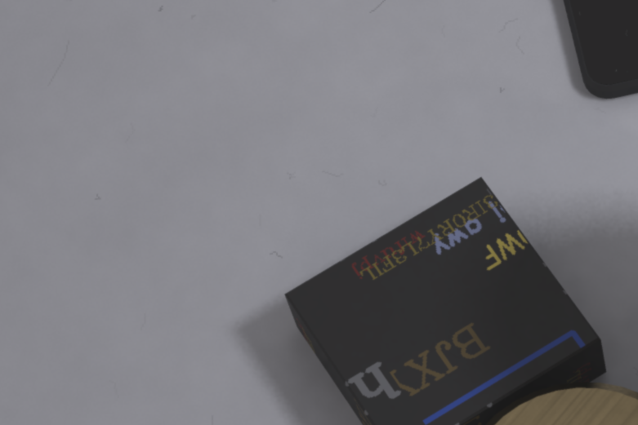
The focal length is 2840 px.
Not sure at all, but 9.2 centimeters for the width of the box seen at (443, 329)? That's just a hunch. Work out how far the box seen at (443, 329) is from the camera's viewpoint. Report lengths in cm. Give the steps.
Physical size ≈ 8.2 cm
Opposite edges: (343, 395), (549, 269)
Size in pixels = √((549 - 343)² + (395 - 269)²) = 241 px
Depth = focal length × physical size / size in pixels = 2840 × 8.2 / 241 = 96.6 cm
